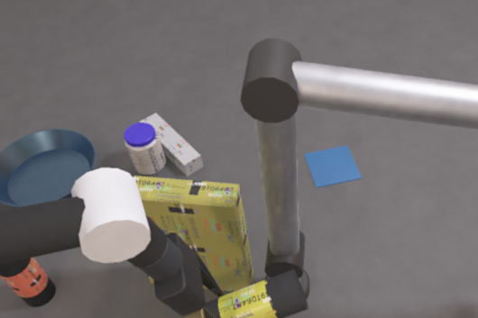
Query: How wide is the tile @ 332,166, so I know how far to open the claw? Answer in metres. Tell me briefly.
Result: roughly 0.105 metres
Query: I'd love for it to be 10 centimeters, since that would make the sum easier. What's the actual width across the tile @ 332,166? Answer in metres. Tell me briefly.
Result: 0.105 metres, roughly.
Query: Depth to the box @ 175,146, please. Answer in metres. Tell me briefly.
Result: Roughly 1.165 metres from the viewpoint.
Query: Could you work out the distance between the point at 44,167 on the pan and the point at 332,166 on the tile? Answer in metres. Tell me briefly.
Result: I get 0.681 metres.
